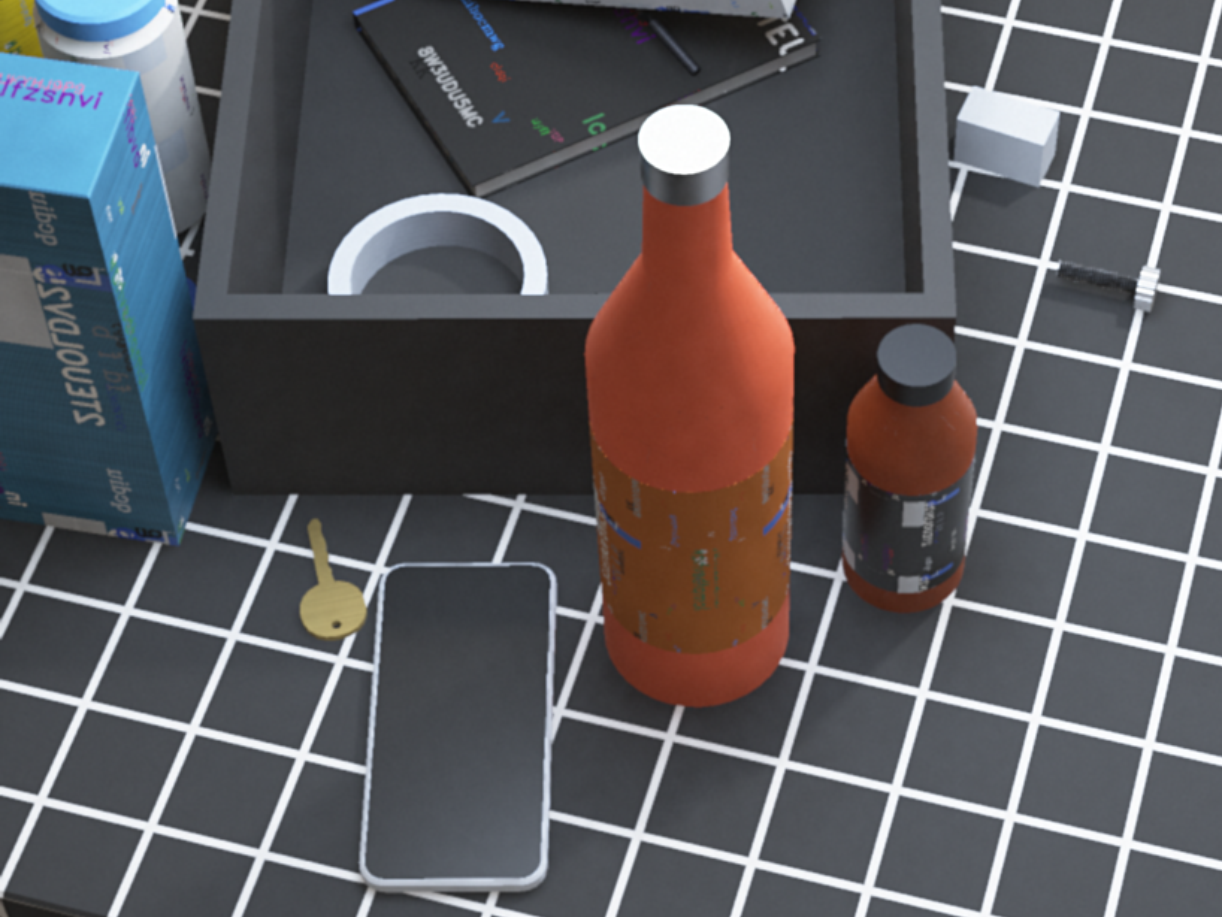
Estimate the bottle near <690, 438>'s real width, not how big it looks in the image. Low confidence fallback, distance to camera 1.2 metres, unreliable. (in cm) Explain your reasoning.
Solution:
Depth ≈ 116.9 cm
Endpoints: (589, 406), (792, 406)
Size in the image = 792 - 589 = 203 px
Focal length ≈ 3210 px
Real size = depth * size in the image / focal length = 116.9 * 203 / 3210 = 7.4 cm
